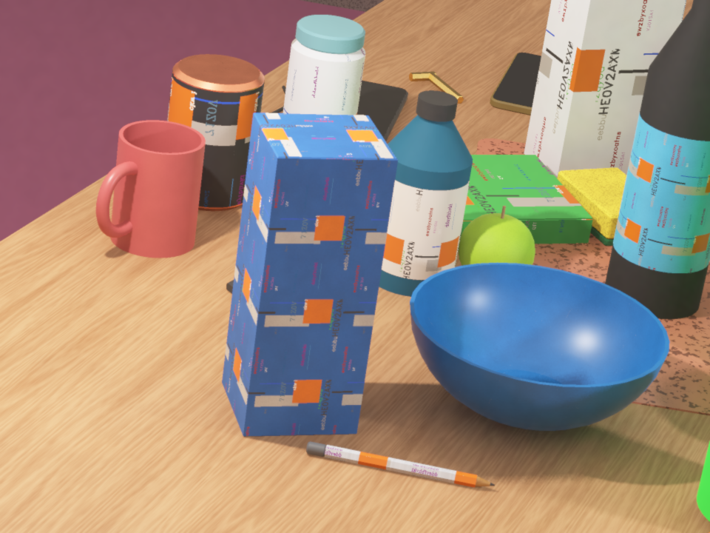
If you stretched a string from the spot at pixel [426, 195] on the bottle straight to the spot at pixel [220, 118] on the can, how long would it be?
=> Around 0.19 metres
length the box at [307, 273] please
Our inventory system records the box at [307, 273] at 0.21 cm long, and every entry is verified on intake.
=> That 0.21 cm doesn't fit this picture. I'd estimate 0.21 metres.
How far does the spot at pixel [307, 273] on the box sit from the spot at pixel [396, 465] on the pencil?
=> Around 0.14 metres
